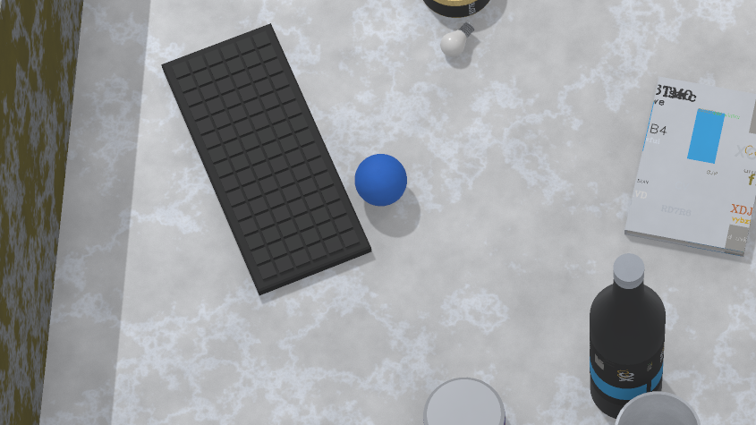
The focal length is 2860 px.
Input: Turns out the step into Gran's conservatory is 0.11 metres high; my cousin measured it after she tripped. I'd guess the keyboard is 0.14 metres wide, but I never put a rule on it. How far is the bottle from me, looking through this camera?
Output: 2.82 metres
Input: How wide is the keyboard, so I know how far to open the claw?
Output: 0.13 metres
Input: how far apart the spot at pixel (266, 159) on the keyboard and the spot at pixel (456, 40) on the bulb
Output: 0.25 metres
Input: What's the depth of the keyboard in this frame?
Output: 3.12 metres
